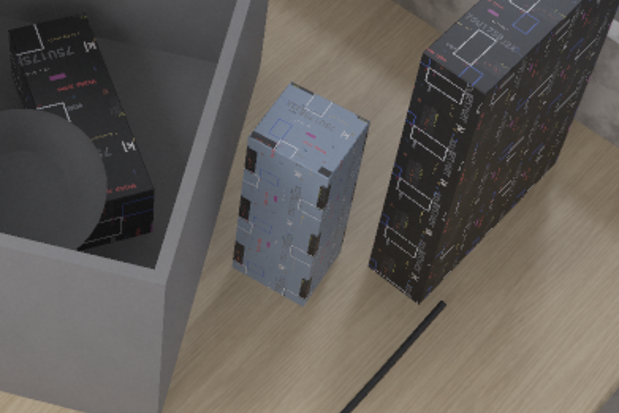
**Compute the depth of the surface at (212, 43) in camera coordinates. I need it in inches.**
~55 in.

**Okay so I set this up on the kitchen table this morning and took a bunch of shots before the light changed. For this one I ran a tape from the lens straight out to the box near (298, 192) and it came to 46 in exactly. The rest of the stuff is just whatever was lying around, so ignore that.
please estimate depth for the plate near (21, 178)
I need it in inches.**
~48.8 in.

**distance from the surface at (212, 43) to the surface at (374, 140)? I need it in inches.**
~6.7 in.

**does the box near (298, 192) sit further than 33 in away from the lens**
Yes.

